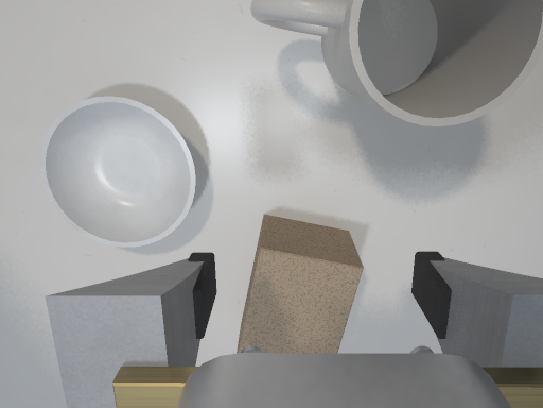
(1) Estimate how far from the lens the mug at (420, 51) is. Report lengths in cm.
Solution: 23.6 centimetres
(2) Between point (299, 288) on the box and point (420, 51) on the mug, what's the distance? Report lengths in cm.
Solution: 14.7 centimetres
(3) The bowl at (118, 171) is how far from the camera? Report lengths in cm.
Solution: 26.2 centimetres
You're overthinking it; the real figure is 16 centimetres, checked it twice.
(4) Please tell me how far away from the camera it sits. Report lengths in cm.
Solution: 16 centimetres
